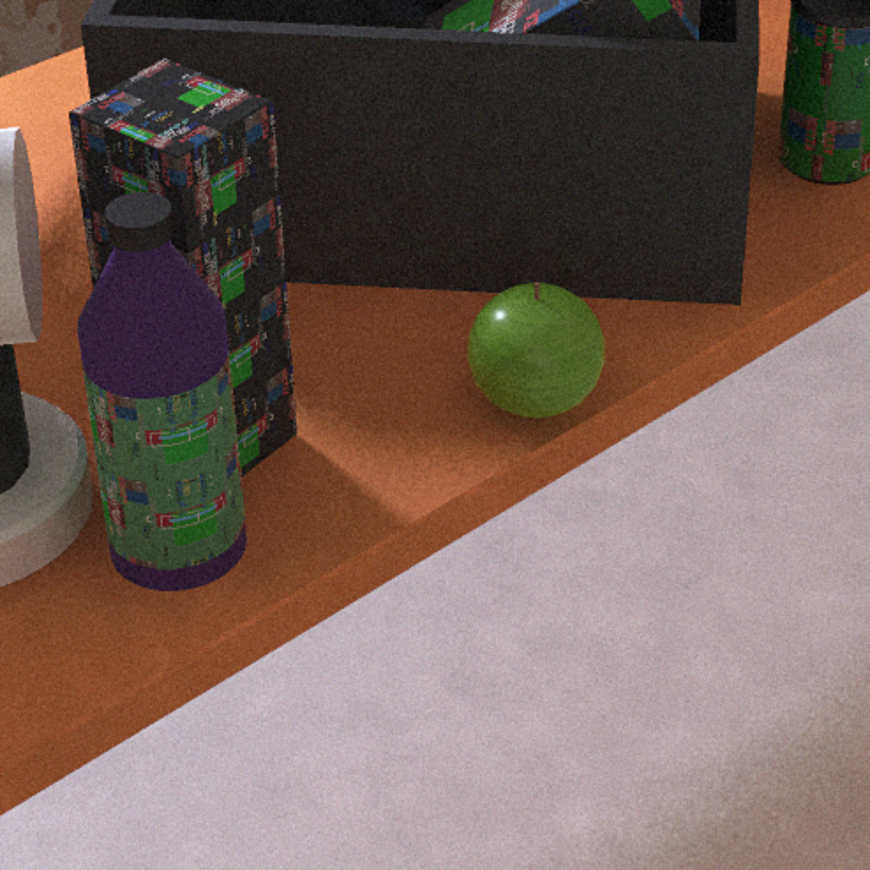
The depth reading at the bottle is 98cm.
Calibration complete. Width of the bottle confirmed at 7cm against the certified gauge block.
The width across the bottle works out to 7cm.
